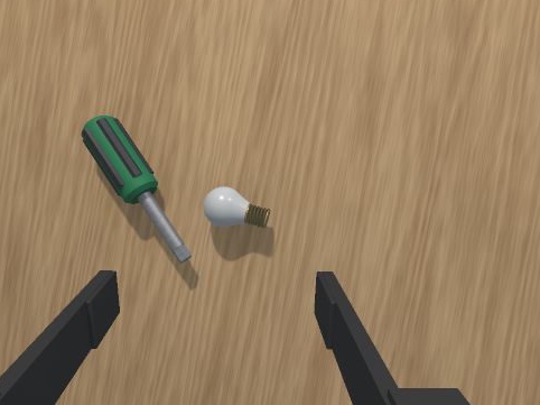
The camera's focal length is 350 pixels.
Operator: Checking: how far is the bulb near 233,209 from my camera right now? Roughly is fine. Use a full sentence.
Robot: In camera coordinates, the bulb near 233,209 has a depth of 9 in.
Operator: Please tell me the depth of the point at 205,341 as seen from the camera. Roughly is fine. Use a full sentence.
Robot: Relative to the camera, the point at 205,341 sits at a depth of 10 in.
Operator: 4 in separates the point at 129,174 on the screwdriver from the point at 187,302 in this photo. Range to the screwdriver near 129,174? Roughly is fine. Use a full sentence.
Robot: In camera coordinates, the screwdriver near 129,174 has a depth of 9 in.
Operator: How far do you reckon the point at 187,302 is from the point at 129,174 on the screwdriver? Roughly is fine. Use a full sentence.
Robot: Measured in 3D, the distance from the point at 129,174 on the screwdriver to the point at 187,302 is 4 in.
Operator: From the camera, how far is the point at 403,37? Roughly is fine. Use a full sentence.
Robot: The z-distance from the camera to the point at 403,37 is 10 in.
